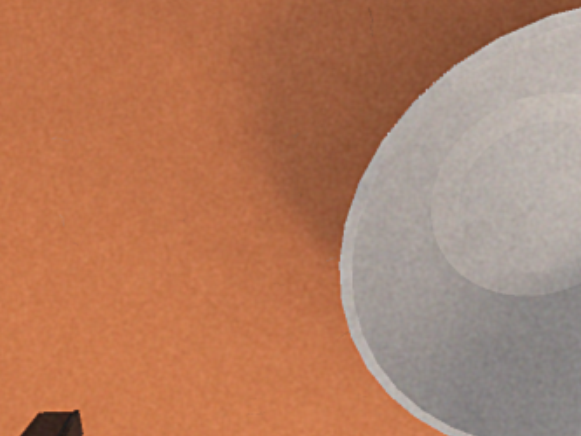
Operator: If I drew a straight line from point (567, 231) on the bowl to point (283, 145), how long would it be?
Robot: 9.2 centimetres
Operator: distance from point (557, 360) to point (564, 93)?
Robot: 8.3 centimetres
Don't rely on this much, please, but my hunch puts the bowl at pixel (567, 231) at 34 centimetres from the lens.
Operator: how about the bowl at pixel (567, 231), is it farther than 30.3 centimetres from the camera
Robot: Nope
